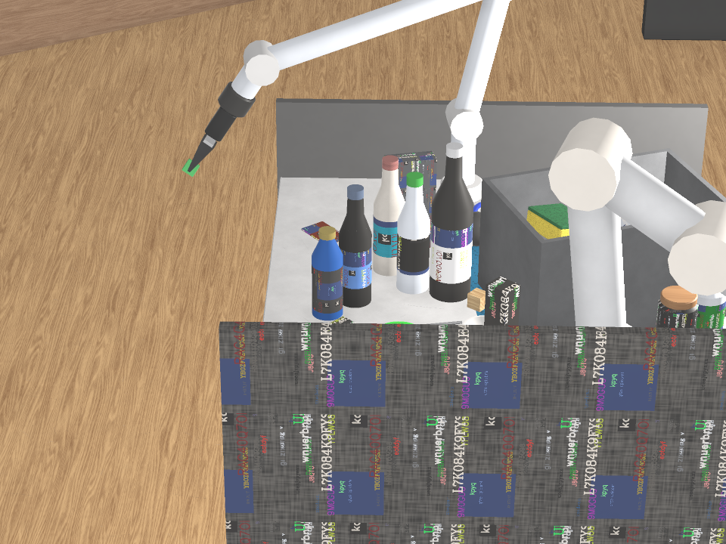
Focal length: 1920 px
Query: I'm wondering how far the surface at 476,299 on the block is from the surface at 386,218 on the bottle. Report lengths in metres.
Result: 0.23 m.
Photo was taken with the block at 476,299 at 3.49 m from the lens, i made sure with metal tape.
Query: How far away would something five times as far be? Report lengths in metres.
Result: 17.45 m.
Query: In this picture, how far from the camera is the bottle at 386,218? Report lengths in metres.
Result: 3.55 m.
